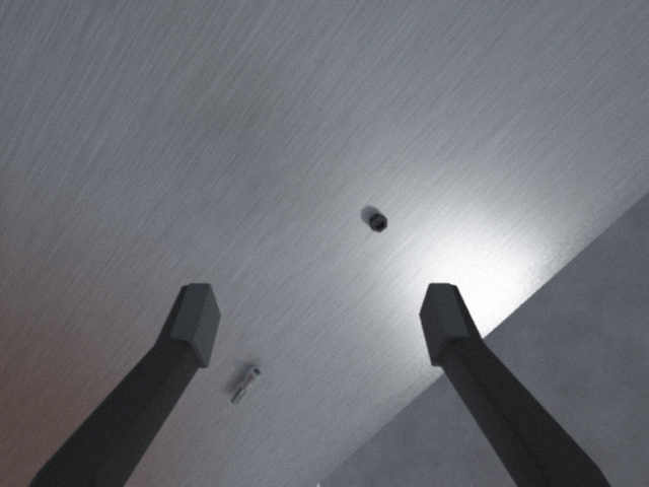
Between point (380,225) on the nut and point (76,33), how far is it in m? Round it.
0.17
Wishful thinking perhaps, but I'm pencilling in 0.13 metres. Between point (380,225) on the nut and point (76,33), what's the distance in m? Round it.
0.17
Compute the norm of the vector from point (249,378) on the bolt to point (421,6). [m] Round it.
0.24
